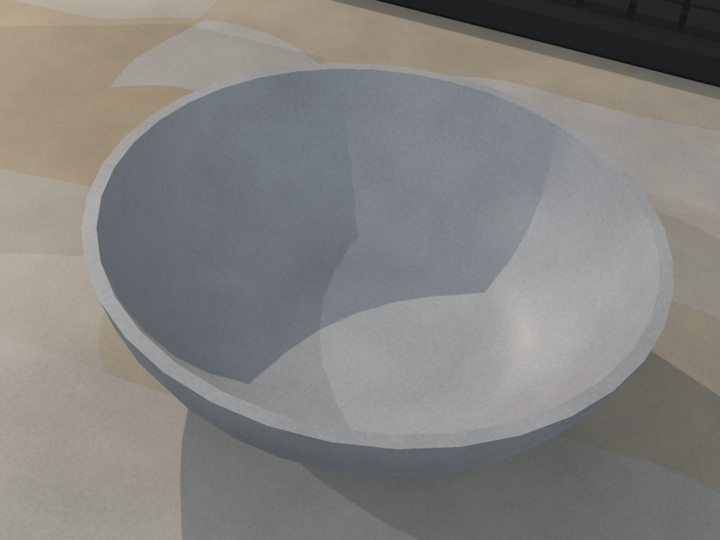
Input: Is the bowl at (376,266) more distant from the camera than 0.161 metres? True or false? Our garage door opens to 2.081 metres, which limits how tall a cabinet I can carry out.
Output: true
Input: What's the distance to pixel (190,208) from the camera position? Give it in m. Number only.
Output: 0.231
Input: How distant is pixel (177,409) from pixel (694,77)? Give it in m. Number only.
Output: 0.233
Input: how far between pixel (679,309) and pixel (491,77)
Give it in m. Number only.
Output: 0.121
